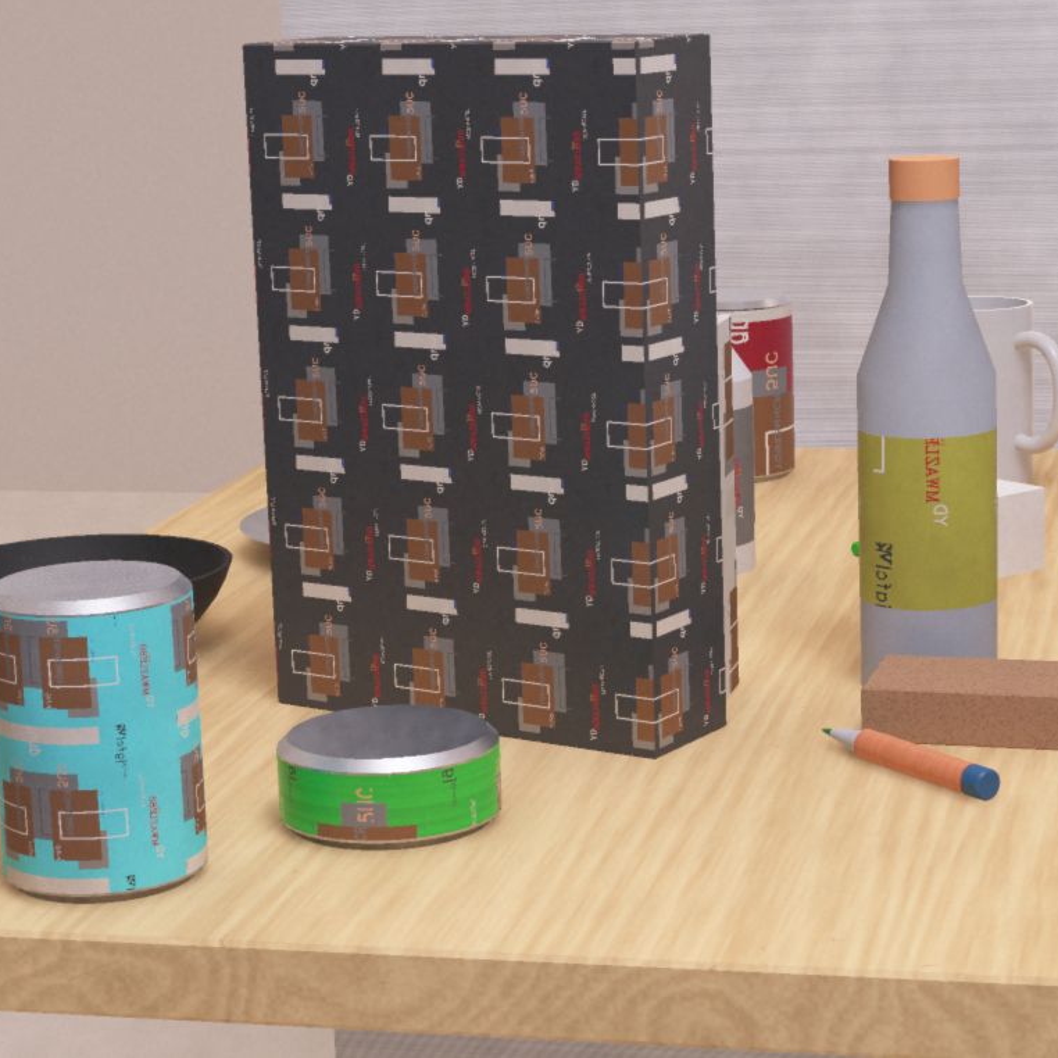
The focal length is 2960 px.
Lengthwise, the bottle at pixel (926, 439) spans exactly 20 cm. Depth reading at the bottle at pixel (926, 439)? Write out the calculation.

True size ≈ 20.0 cm, as given
Edges: (924, 156), (928, 655)
Size in pixels = √((928 - 924)² + (655 - 156)²) = 499 px
Depth = focal length × true size / size in pixels = 2960 × 20.0 / 499 = 118.6 cm
